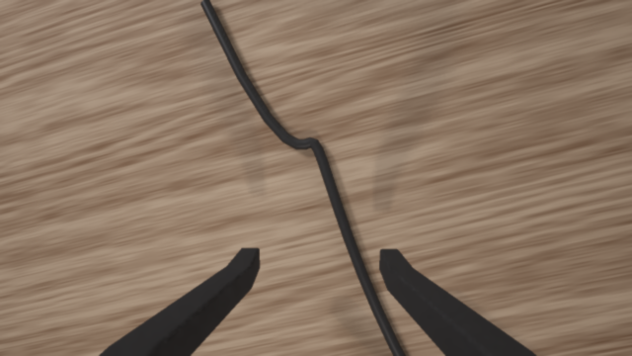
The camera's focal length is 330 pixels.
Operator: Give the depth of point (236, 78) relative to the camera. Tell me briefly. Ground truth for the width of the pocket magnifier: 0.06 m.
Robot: Along the camera's viewing axis, point (236, 78) is 0.196 m out.
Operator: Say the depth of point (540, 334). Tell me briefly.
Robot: The depth of point (540, 334) is 0.176 m.
